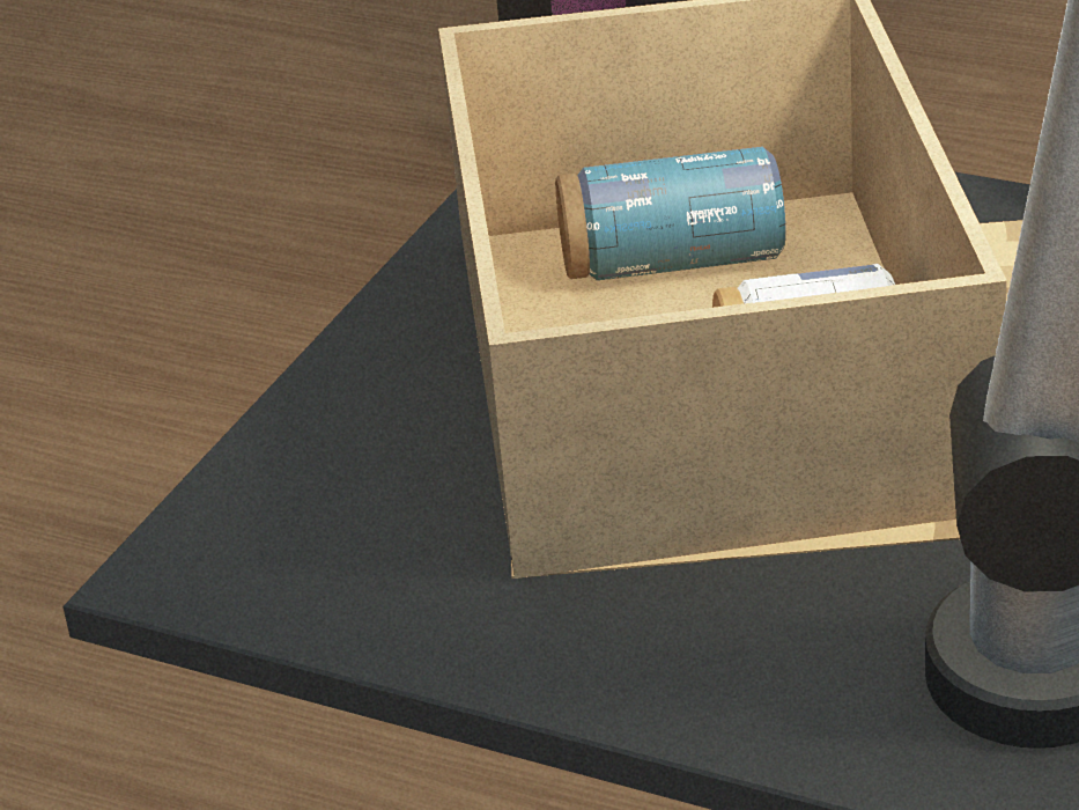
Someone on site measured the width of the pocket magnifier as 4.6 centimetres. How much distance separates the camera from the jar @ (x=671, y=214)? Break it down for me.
True span: about 7.8 cm
Edges: (664, 159), (678, 270)
Span in the image = sqrt((678 - 664)^2 + (270 - 159)^2) = 112 px
Focal length: about 2520 px
Distance from the camera = focal length * true span / span in the image = 2520 * 7.8 / 112 = 175.5 cm
